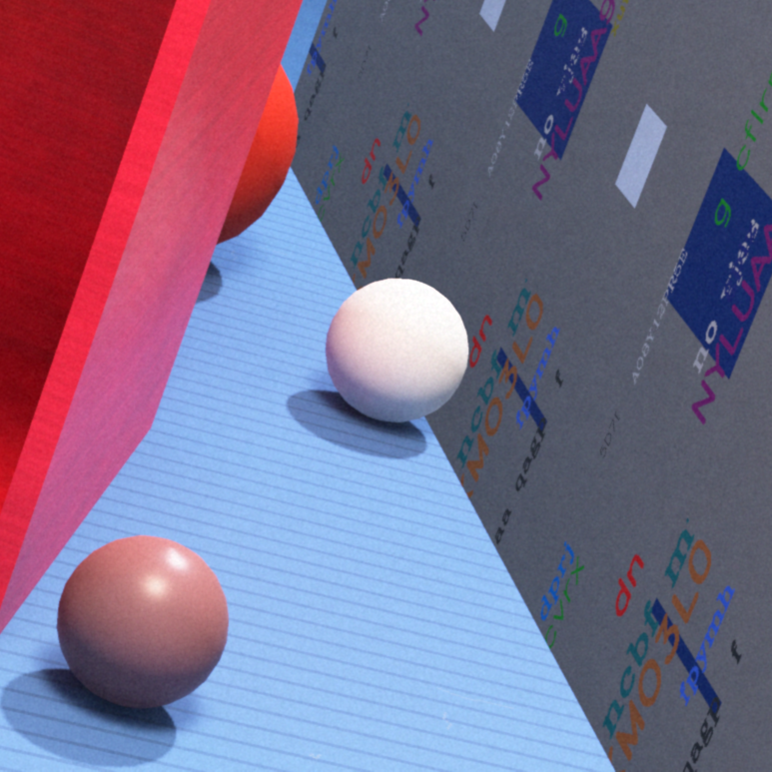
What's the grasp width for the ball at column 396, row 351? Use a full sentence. The true width of the ball at column 396, row 351 is 3.9 cm.
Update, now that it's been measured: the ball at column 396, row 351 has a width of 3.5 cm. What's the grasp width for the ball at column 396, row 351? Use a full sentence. The ball at column 396, row 351 measures 3.5 cm across.
